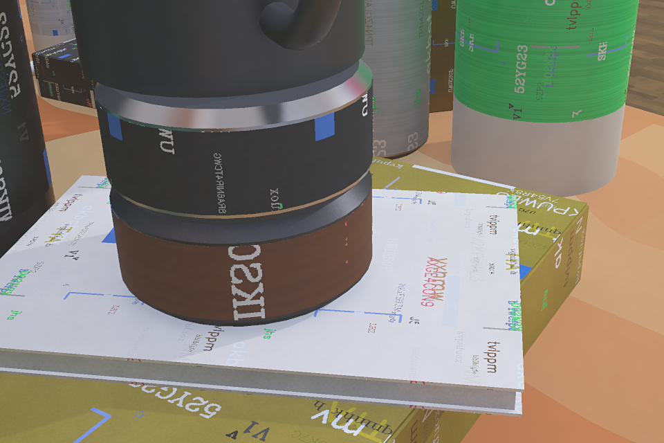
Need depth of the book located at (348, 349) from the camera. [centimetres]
26.3 cm
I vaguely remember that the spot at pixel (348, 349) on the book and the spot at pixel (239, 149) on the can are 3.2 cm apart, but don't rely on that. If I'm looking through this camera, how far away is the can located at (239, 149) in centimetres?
24.4 cm
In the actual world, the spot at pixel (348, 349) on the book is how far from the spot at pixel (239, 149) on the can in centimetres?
6.7 cm
